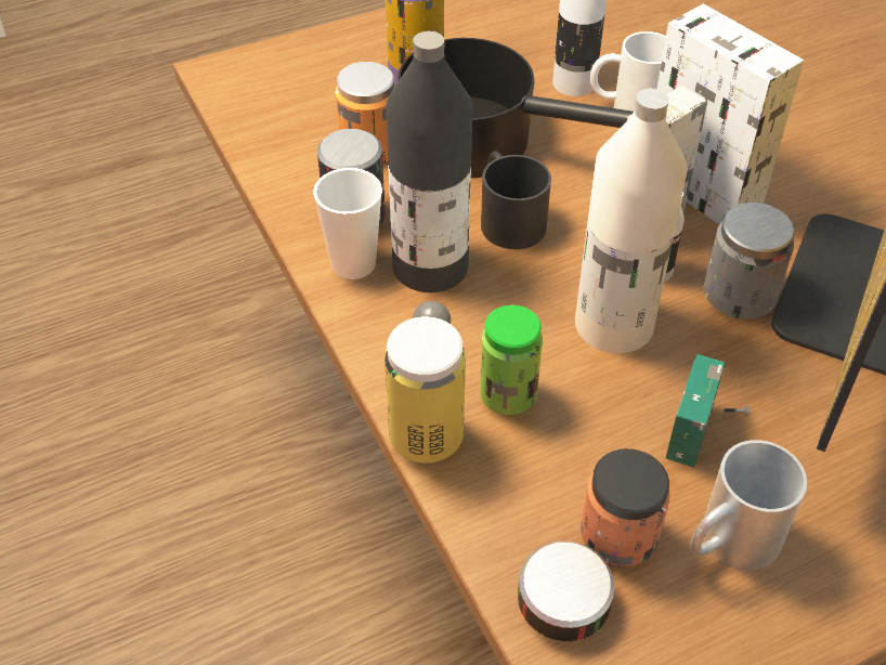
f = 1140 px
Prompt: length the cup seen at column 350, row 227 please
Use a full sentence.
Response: The true length of the cup seen at column 350, row 227, not its pixel size, is 12.4 centimeters.

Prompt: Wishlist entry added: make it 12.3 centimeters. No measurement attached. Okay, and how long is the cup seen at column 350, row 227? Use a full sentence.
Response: The overall length of the cup seen at column 350, row 227 works out to 12.4 centimeters.

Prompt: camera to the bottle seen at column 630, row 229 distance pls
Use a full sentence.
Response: The bottle seen at column 630, row 229 has a depth from the camera of 109.9 centimeters.

